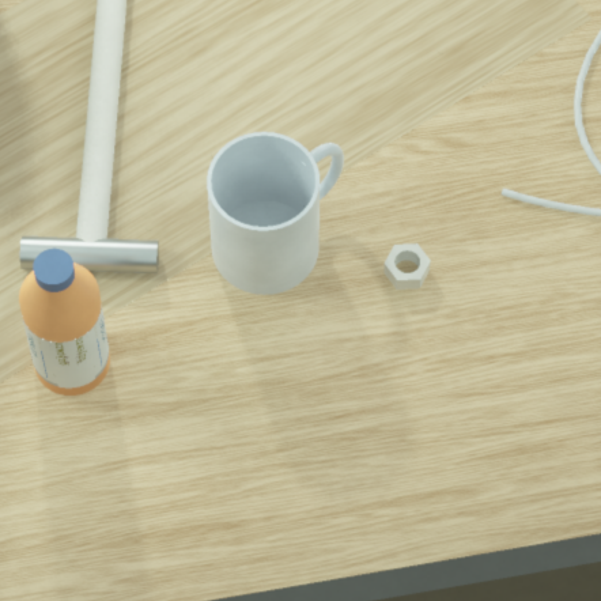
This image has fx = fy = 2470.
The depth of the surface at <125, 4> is 6.9 feet.
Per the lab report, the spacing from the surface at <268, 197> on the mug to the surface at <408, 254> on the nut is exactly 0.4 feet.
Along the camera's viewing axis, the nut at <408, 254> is 6.4 feet out.
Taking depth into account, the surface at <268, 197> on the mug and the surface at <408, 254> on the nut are 0.4 feet apart.
